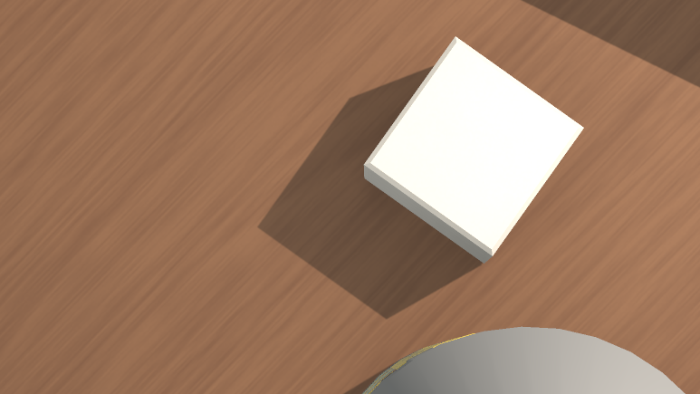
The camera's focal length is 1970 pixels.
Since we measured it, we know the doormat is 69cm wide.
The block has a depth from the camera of 49cm.
